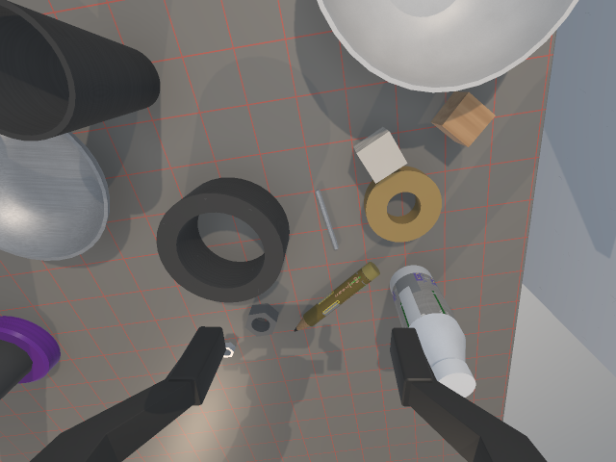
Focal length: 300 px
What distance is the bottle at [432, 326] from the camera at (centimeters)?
24.1
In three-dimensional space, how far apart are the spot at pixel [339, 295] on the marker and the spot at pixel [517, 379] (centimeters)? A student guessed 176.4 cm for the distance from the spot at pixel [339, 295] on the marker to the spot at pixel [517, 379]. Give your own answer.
186.8
